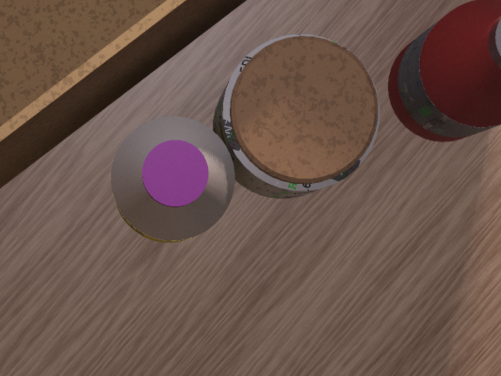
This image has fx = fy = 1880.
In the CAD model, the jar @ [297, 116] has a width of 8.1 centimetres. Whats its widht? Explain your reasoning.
Physical size ~ 8.1 cm (your figure)
No estimate is needed, so the answer is 8.1 cm.
